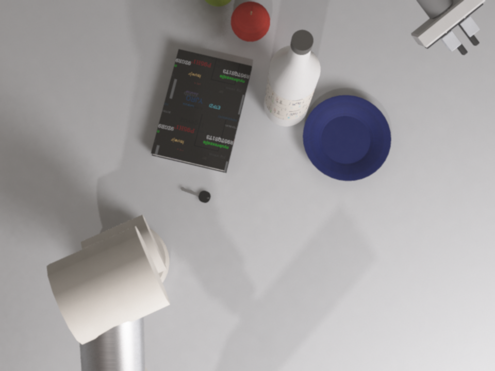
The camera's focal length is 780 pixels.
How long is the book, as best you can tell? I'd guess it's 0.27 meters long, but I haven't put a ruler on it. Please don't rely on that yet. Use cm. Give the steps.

Depth ≈ 132.7 cm
Edge pixels: (188, 164), (214, 57)
Size in the image = √((214 − 188)² + (164 − 57)²) = 110 px
Actual size = depth × size in the image / focal length = 132.7 × 110 / 780 = 18.7 cm
